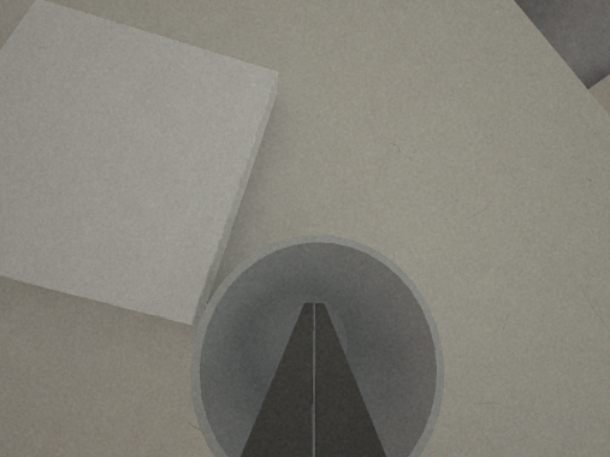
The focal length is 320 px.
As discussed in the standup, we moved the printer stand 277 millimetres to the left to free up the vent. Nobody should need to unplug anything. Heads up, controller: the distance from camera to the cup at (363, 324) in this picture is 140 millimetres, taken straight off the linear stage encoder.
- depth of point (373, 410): 115 millimetres
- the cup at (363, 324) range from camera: 140 millimetres
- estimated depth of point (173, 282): 139 millimetres
